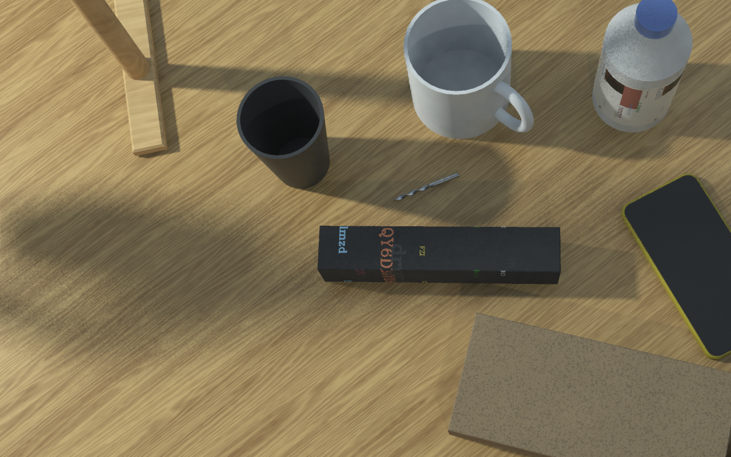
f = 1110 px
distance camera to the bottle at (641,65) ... 84.8 centimetres
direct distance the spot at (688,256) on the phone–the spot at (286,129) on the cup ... 35.7 centimetres
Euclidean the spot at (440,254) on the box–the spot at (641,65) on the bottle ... 21.6 centimetres
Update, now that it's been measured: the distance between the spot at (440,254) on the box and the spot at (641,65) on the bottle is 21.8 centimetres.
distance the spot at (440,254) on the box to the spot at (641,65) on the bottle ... 21.8 centimetres
